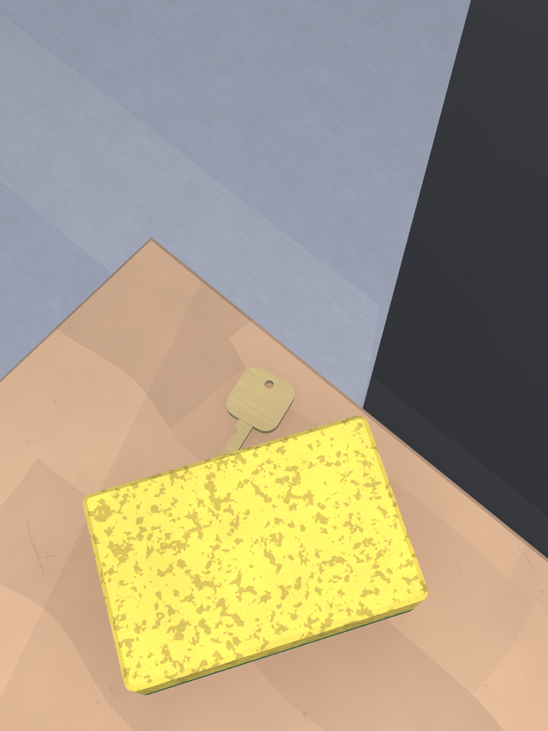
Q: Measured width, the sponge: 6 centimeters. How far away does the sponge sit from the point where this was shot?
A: 26.8 centimeters.
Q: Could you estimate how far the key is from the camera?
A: 31.2 centimeters.
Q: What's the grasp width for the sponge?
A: 6 centimeters.
